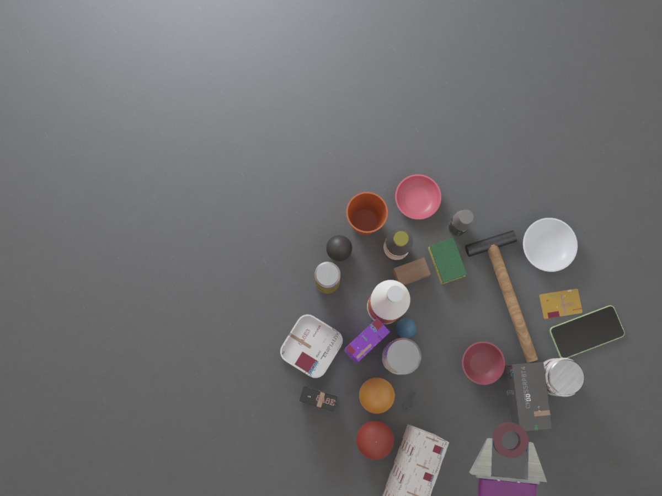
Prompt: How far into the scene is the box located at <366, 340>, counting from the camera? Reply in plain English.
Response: The camera is 162 centimetres from the box located at <366, 340>.

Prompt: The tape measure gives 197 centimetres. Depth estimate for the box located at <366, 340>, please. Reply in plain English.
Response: The depth is 197 centimetres.

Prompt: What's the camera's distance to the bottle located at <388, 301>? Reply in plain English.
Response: 189 centimetres from the camera.

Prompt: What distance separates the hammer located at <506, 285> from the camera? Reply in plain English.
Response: It's 218 centimetres away.

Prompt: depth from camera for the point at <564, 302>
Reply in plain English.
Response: The depth is 220 centimetres.

